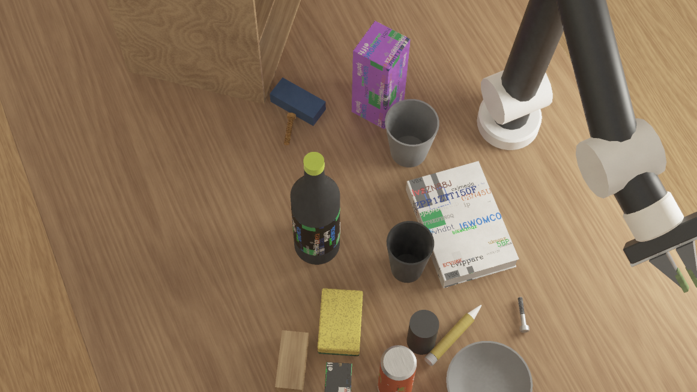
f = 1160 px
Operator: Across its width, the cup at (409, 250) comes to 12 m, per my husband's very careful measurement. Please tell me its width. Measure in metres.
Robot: That 12 m doesn't fit this picture. I'd estimate 0.07 m.
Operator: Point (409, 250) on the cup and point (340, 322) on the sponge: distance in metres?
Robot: Estimated: 0.17 m.
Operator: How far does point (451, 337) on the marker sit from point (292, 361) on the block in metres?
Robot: That's roughly 0.26 m.
